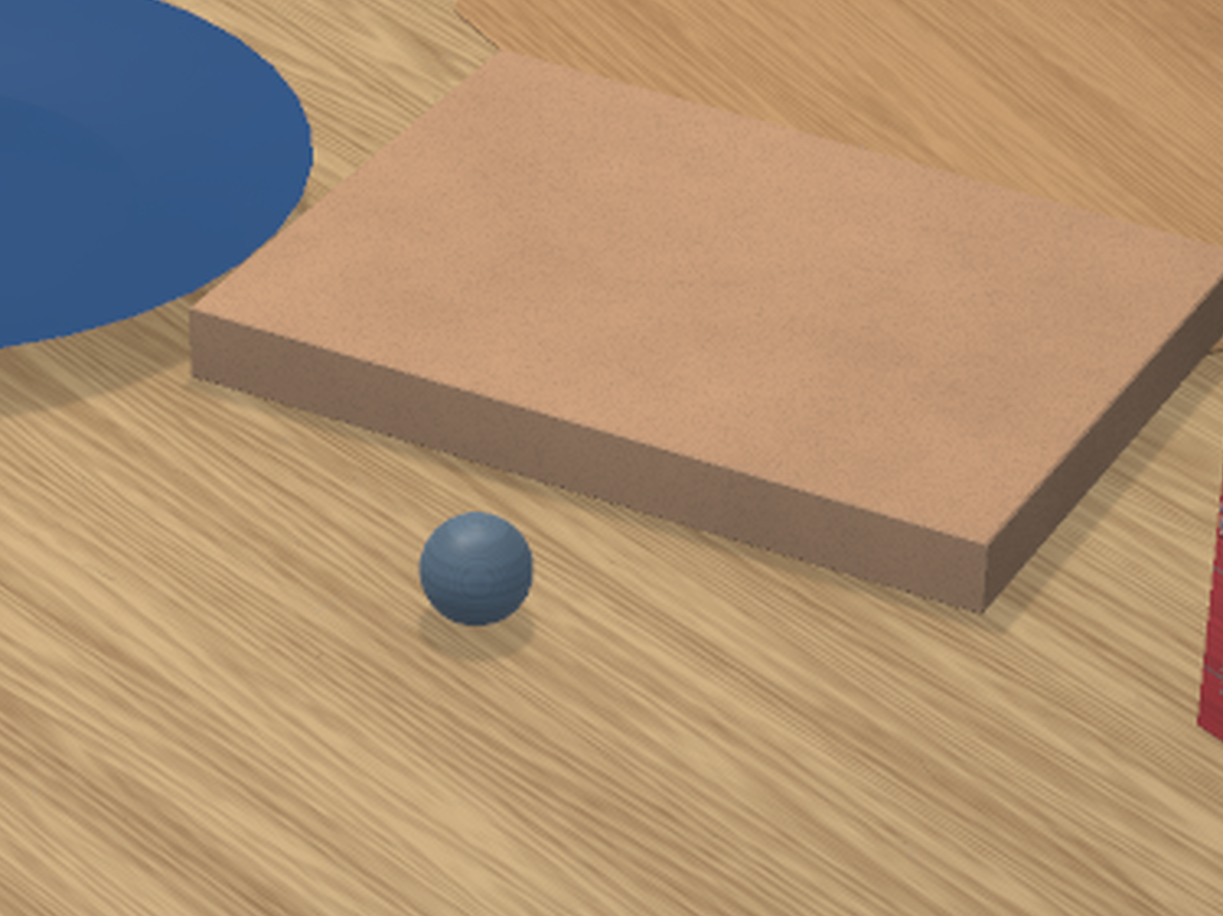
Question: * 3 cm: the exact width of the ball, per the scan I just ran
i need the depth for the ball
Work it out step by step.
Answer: Real span ≈ 3.0 cm (from the question)
Opposite edges: (422, 568), (533, 568)
Apparent span = 533 - 422 = 111 px
Focal length ≈ 5690 px
Distance = focal length × real span / apparent span = 5690 × 3.0 / 111 = 153.8 cm
